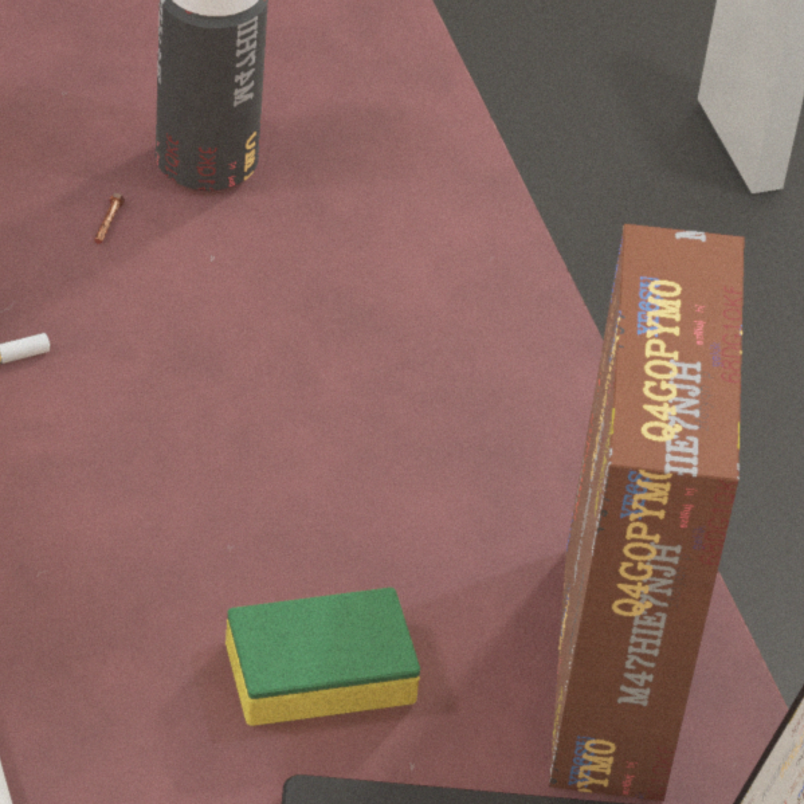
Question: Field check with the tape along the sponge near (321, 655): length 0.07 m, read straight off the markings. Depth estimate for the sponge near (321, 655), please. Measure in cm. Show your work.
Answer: Physical size = 7.0 cm (as stated)
Opposite edges: (233, 667), (412, 643)
Size in the image = √((412 − 233)² + (667 − 643)²) = 181 px
Focal length ≈ 3130 px
Distance = focal length × physical size / size in the image = 3130 × 7.0 / 181 = 121.0 cm
